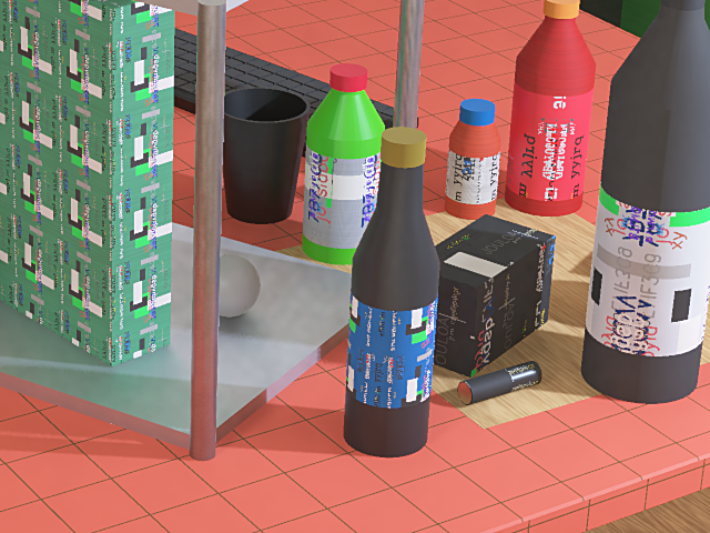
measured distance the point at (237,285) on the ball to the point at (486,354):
0.19 m
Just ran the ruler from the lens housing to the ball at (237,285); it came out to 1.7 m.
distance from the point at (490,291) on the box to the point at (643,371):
0.13 m
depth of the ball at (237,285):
1.7 m
